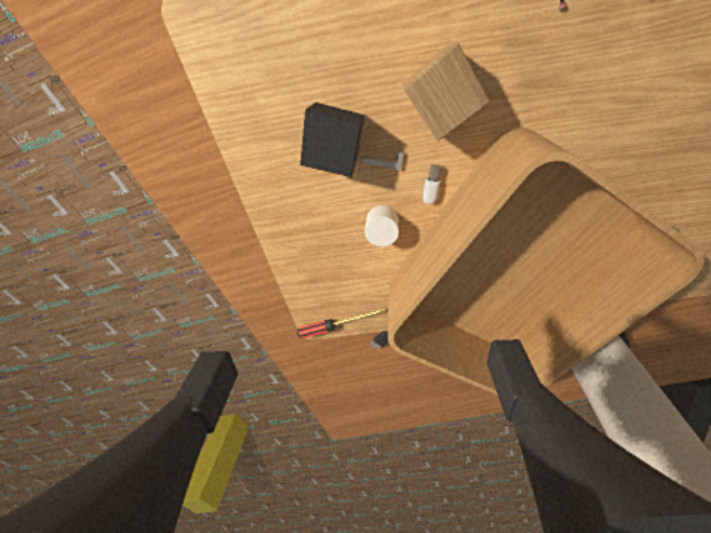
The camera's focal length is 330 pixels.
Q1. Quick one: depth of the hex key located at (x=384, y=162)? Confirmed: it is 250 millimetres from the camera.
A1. It's 250 millimetres away.

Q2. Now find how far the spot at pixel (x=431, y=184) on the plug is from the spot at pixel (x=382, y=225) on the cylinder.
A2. It comes to 50 millimetres.

